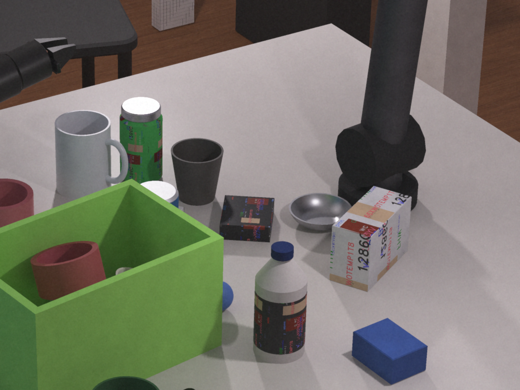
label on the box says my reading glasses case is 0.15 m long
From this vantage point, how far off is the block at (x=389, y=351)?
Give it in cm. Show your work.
Real span ≈ 9.8 cm
Endpoints: (360, 329), (419, 372)
Span in the image = √((419 − 360)² + (372 − 329)²) = 73 px
Focal length ≈ 2040 px
Distance from the camera = focal length × real span ÷ span in the image = 2040 × 9.8 ÷ 73 = 273.9 cm
